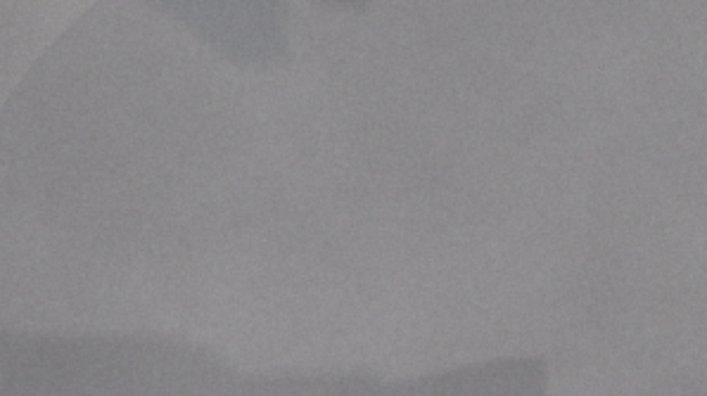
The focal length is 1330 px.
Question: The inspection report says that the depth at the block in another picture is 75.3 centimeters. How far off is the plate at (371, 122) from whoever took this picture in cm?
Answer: 19.5 centimeters

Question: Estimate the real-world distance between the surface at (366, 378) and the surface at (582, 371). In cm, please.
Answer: 3.3 centimeters

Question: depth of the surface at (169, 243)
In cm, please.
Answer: 20 centimeters

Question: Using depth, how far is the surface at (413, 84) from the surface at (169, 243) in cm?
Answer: 4.4 centimeters

